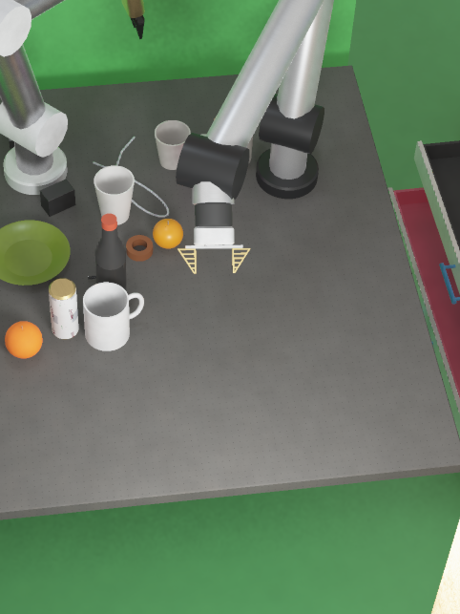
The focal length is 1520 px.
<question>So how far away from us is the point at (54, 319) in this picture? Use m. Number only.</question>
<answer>2.94</answer>
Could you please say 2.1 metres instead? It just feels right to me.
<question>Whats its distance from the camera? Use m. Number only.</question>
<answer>2.94</answer>
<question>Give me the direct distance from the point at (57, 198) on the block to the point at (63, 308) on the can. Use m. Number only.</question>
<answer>0.34</answer>
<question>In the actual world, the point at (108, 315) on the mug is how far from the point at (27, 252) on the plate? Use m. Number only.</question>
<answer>0.24</answer>
